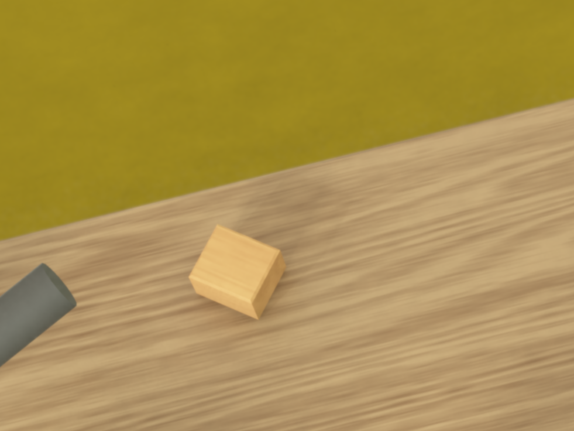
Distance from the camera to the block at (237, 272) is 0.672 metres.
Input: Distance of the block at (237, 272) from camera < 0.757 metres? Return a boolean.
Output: True
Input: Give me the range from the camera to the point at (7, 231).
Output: Along the camera's viewing axis, the point at (7, 231) is 1.306 metres out.
